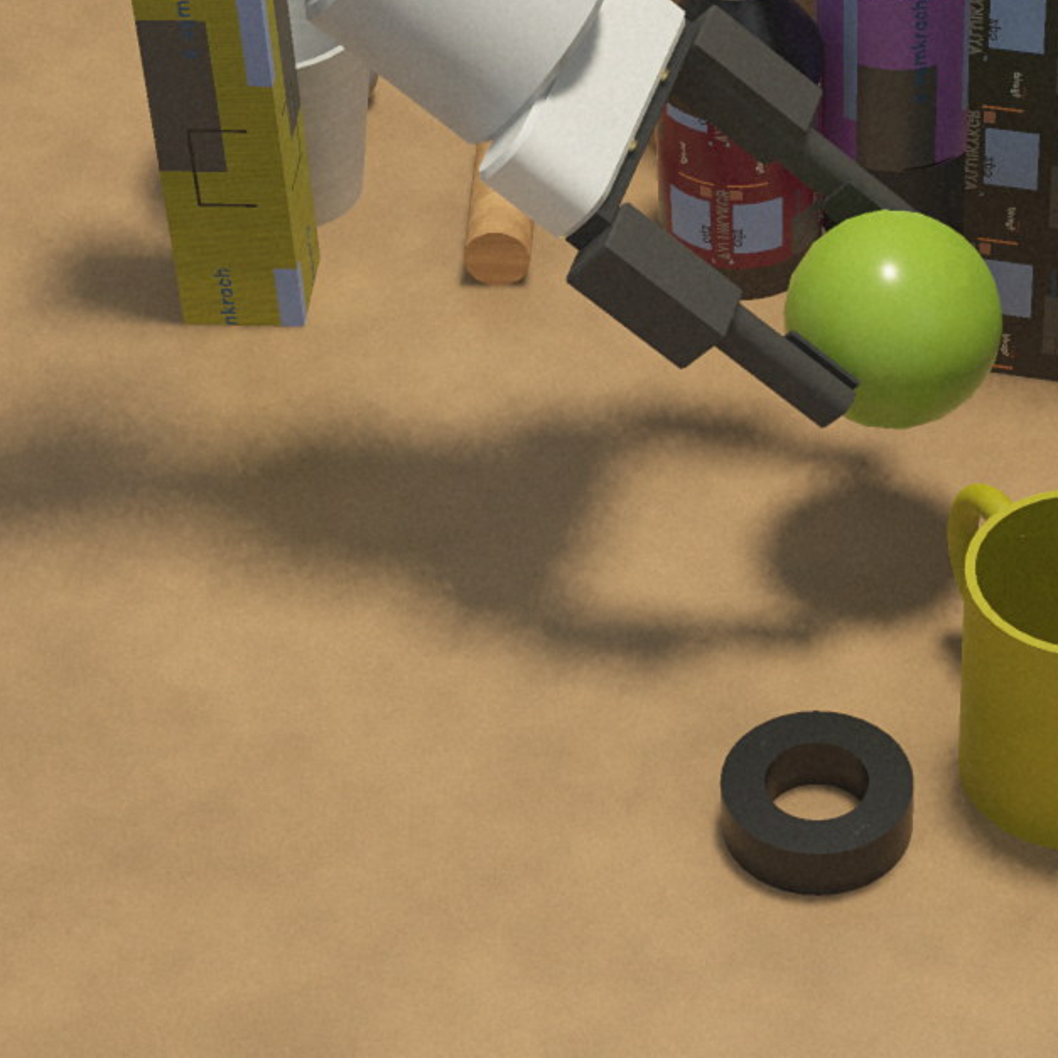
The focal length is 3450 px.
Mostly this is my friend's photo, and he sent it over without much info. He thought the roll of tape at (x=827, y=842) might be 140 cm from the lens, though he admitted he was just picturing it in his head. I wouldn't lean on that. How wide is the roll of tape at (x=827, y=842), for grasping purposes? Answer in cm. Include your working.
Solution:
Distance: about 105.2 cm
Edges: (721, 803), (912, 803)
Apparent size = 912 - 721 = 191 px
Physical size = distance * apparent size / focal length = 105.2 * 191 / 3450 = 5.8 cm
